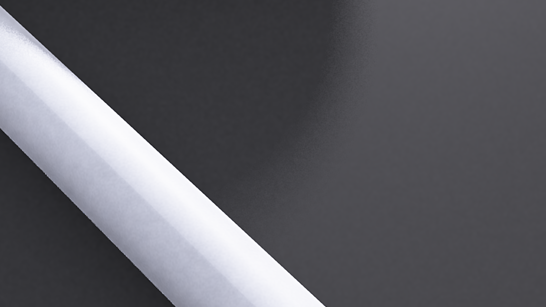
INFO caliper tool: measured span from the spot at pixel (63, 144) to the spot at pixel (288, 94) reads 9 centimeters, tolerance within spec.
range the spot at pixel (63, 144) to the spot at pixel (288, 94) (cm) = 9
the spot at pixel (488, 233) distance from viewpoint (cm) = 35
